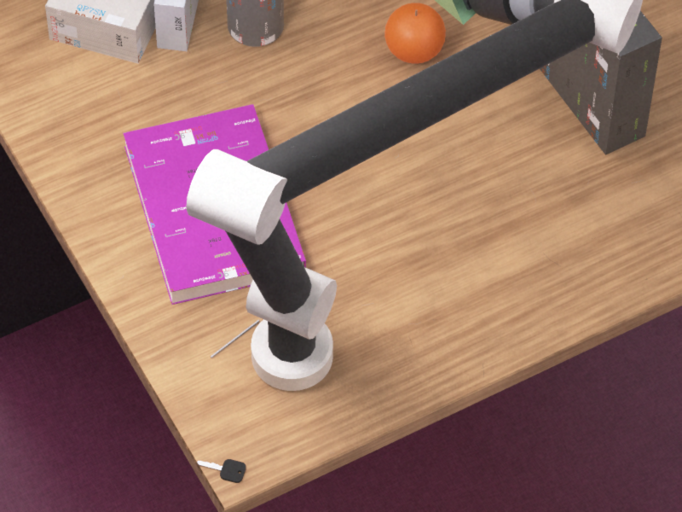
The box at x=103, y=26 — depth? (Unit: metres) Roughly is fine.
Approximately 3.5 metres.
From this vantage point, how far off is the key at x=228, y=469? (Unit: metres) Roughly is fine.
Approximately 3.2 metres.
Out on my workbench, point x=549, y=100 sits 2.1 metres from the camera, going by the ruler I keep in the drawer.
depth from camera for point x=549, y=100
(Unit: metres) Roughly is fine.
2.1 metres.
